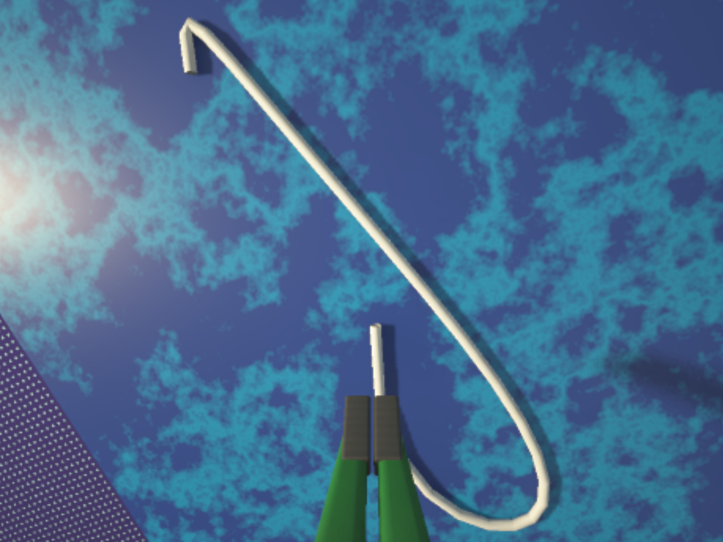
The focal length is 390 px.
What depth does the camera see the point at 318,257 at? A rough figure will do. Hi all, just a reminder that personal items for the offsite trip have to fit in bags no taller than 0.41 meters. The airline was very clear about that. approximately 0.19 meters
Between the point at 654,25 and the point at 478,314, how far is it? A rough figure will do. approximately 0.14 meters
